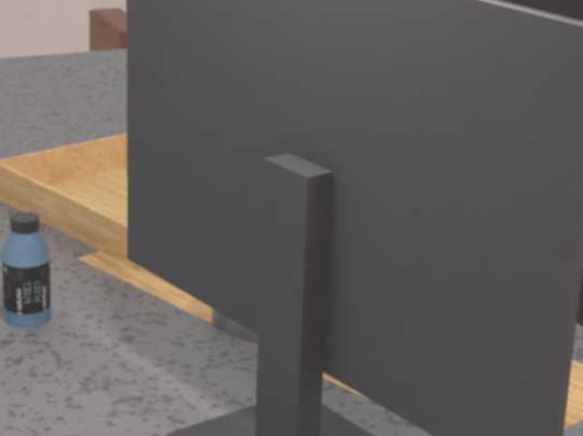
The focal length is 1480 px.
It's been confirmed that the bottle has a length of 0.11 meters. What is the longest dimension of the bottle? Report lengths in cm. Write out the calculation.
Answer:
Physical span ≈ 11.0 cm (as stated)
No estimate is needed, so the answer is 11.0 cm.
